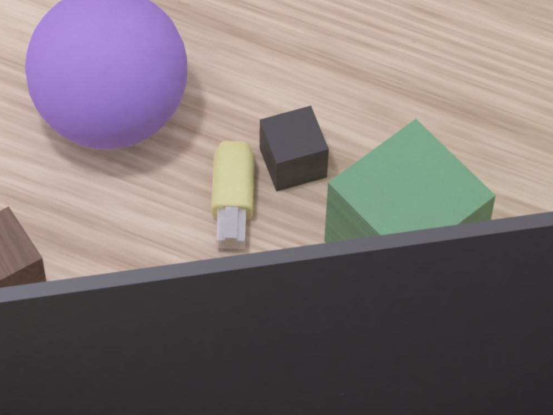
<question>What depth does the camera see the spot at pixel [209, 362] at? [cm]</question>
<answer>73.4 cm.</answer>
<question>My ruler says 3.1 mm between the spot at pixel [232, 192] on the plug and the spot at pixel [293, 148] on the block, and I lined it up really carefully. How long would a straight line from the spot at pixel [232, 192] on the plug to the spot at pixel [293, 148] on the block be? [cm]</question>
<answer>Roughly 3.1 cm. The 3.1 mm figure must have the wrong number or unit.</answer>
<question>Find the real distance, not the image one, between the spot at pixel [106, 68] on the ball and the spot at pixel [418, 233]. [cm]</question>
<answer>20.8 cm.</answer>
